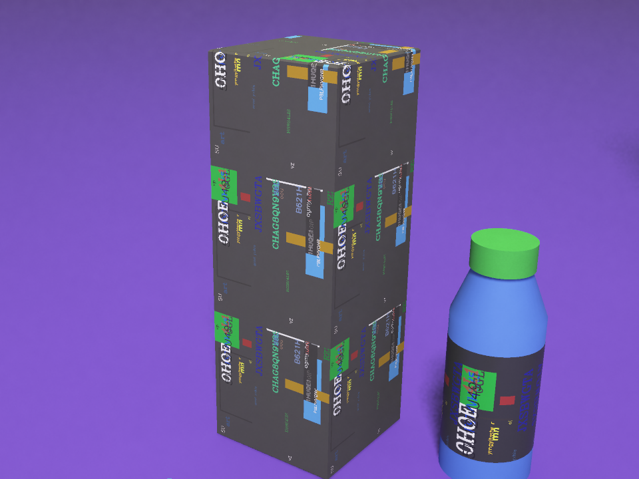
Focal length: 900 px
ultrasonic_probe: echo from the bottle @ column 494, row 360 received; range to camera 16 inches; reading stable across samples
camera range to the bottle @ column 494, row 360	16 inches
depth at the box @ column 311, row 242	15.7 inches
